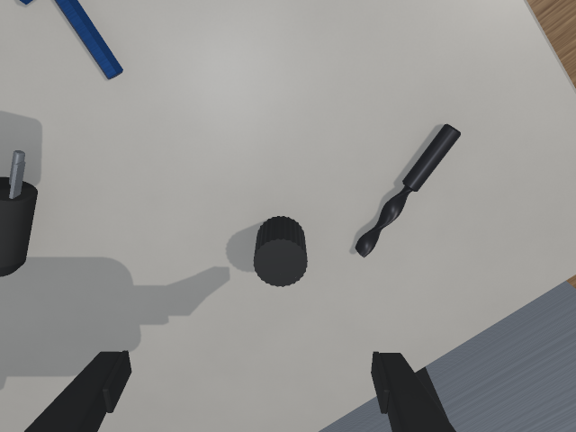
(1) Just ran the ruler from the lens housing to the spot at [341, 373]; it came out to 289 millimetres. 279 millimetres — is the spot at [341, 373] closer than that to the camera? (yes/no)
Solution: No.
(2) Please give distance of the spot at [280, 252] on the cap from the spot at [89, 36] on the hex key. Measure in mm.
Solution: 138 millimetres.
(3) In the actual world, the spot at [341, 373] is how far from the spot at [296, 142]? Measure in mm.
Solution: 161 millimetres.
